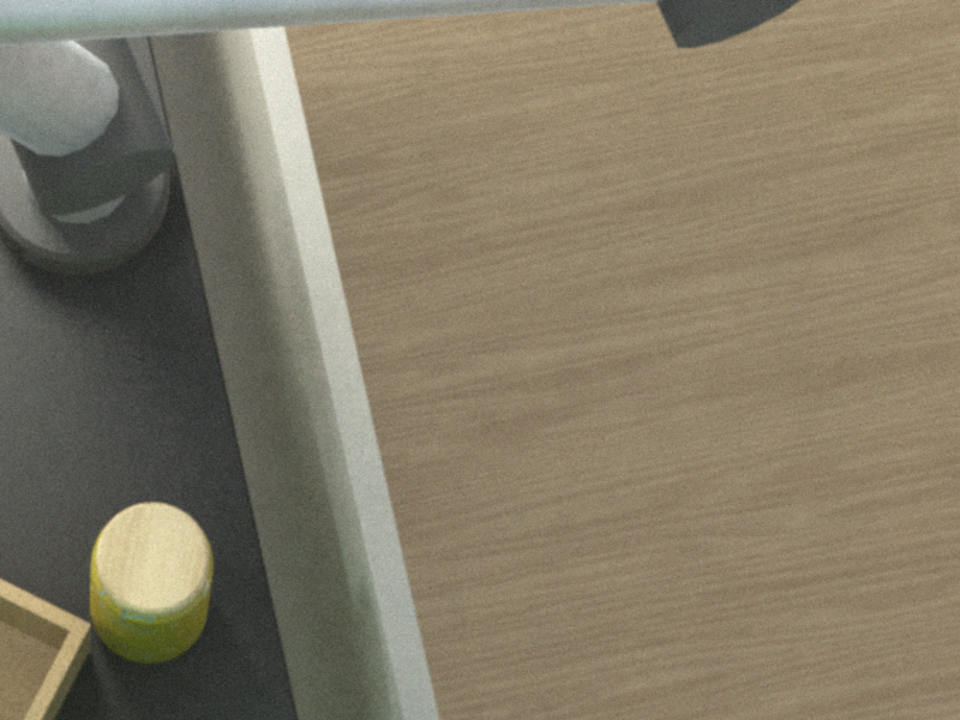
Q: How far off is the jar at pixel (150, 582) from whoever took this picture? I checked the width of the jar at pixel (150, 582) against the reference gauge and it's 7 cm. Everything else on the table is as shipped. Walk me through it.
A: Real size = 7.0 cm, as given
Endpoints: (91, 583), (211, 583)
Size in the image = 211 - 91 = 120 px
Focal length ≈ 5770 px
Depth = focal length · real size / size in the image = 5770 · 7.0 / 120 = 336.6 cm
